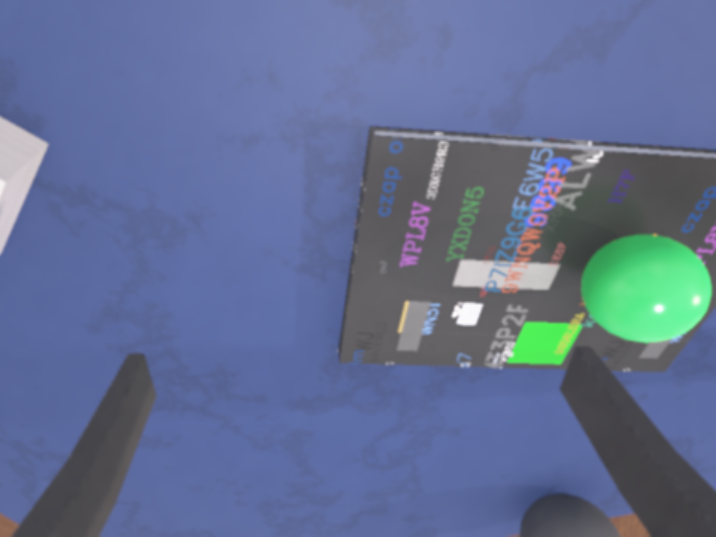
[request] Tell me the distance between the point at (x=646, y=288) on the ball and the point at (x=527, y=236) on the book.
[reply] around 4.7 cm
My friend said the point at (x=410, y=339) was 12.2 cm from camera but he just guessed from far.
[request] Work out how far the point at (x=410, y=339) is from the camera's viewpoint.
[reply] around 23.4 cm
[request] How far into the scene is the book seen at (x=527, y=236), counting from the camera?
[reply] around 20.2 cm
